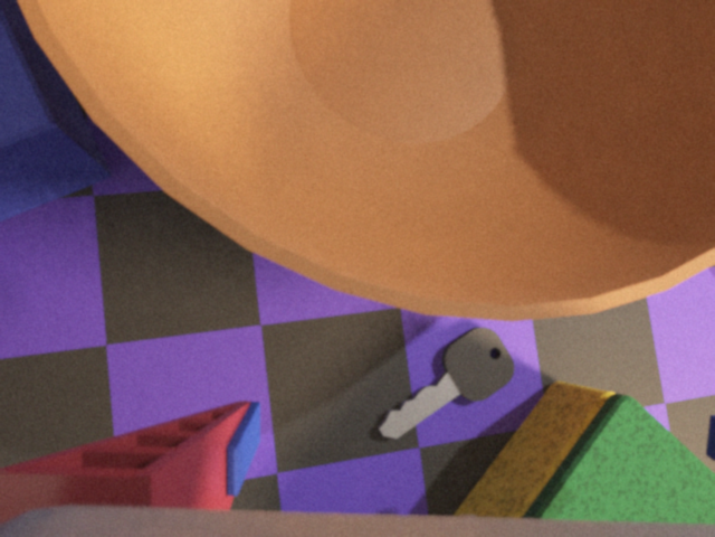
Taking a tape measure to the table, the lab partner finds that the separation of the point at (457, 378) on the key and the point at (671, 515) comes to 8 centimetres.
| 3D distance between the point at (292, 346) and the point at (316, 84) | 10 centimetres |
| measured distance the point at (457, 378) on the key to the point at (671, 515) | 8 centimetres |
